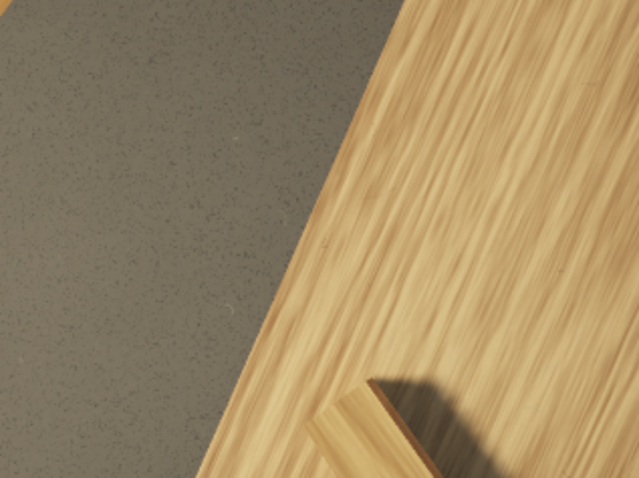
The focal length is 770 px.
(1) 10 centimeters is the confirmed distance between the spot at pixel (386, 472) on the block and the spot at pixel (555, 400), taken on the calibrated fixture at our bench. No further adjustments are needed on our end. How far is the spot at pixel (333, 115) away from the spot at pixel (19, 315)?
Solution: 22.4 centimeters.
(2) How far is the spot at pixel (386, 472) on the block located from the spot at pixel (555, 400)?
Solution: 10 centimeters.
